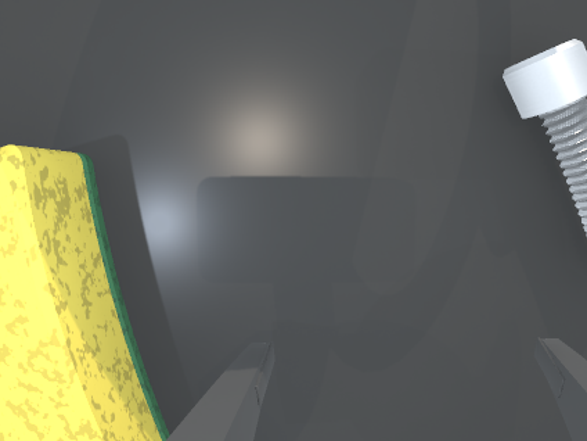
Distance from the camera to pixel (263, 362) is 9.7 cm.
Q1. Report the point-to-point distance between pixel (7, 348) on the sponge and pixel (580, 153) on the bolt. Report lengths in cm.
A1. 14.2

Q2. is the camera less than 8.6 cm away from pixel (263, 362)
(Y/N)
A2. N

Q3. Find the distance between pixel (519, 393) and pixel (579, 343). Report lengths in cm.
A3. 2.6

